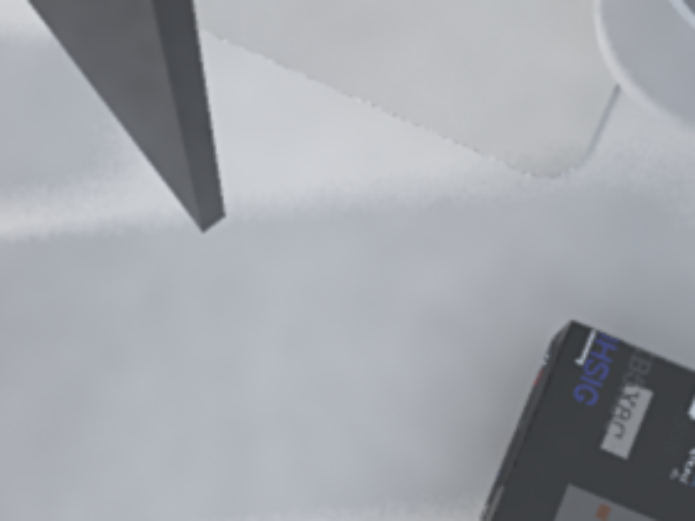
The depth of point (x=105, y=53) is 578 mm.
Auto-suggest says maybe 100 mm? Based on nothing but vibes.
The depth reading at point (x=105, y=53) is 578 mm.
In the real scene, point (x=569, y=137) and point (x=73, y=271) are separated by 170 mm, point to point.
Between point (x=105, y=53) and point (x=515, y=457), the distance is 240 mm.
